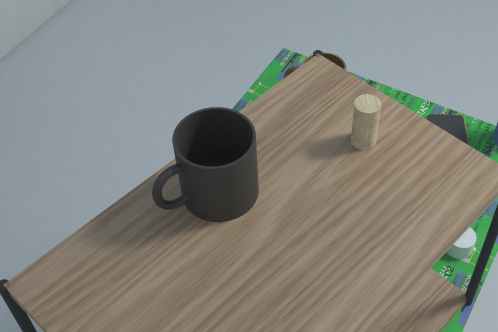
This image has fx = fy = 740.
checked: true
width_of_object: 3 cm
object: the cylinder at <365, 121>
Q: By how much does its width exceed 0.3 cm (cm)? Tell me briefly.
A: That comes to 2.7 cm.
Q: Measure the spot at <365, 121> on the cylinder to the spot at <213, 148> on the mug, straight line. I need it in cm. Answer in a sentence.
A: Between the spot at <365, 121> on the cylinder and the spot at <213, 148> on the mug, the distance is 17.8 cm.
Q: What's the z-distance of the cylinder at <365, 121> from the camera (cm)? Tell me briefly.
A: The depth of the cylinder at <365, 121> is 84.9 cm.
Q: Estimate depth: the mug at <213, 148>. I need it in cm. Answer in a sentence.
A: The range from the camera to the mug at <213, 148> is 84.8 cm.
